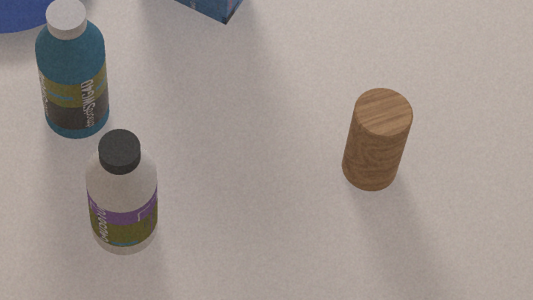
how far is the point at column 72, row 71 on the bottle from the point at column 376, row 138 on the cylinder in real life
around 232 mm
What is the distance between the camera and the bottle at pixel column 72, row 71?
around 940 mm
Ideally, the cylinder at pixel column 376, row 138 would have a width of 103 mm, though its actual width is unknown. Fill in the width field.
around 42 mm
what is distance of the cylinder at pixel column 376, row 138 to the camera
around 919 mm
